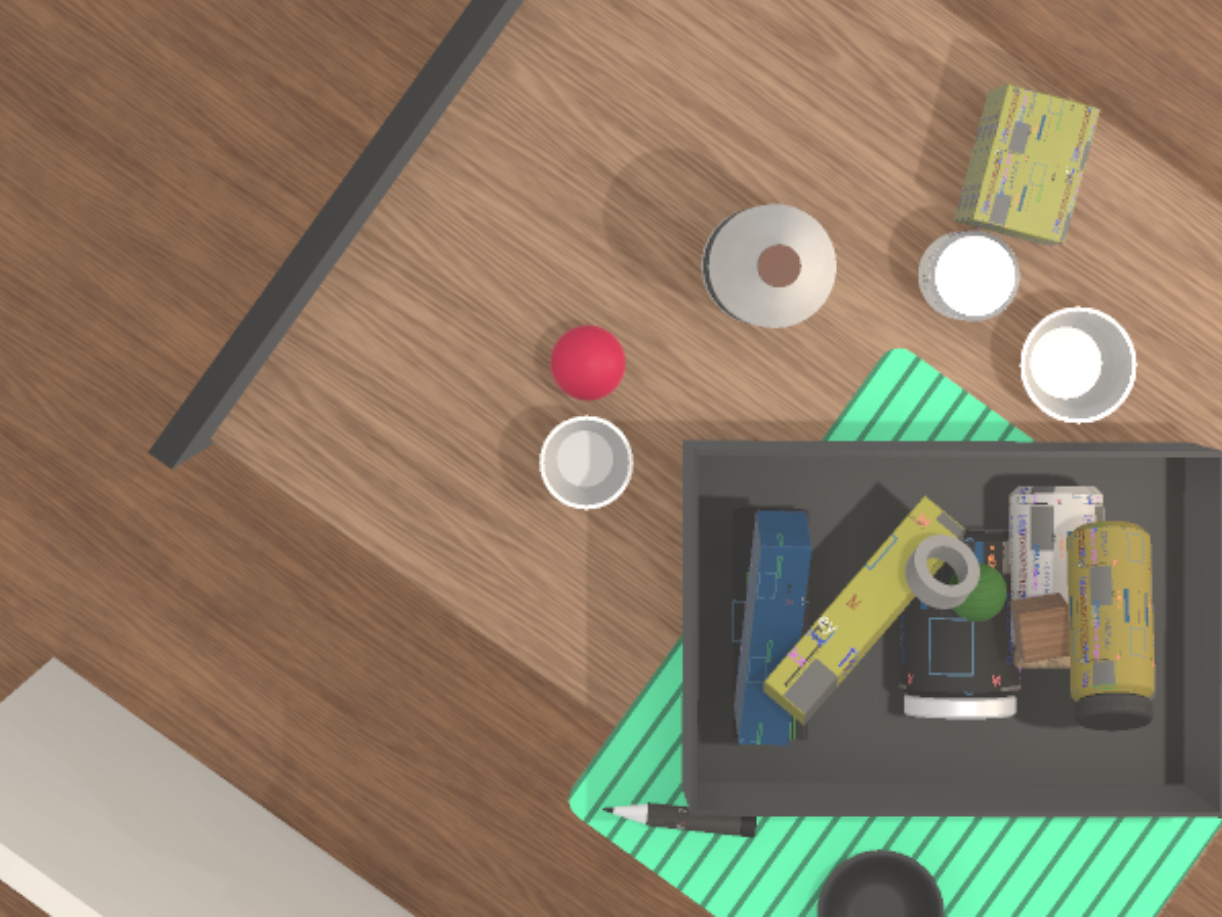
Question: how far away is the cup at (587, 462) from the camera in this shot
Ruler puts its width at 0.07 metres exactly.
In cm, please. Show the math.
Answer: Actual size ≈ 7.0 cm (given)
Edge pixels: (540, 462), (632, 462)
Size in pixels = 632 - 540 = 92 px
Focal length ≈ 5700 px
Distance = focal length × actual size / size in pixels = 5700 × 7.0 / 92 = 433.7 cm
